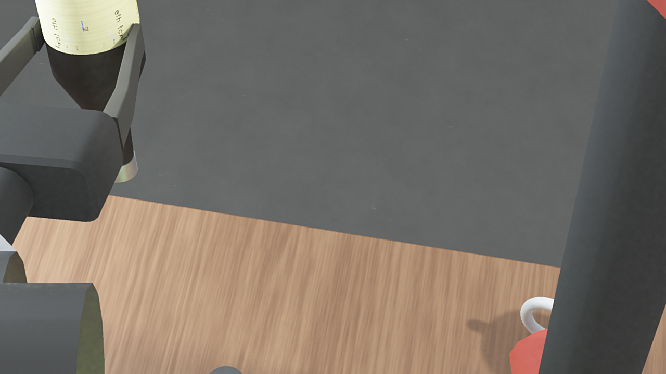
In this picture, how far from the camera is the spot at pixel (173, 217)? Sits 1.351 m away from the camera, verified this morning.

1.351 m.

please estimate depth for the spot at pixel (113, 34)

1.142 m.

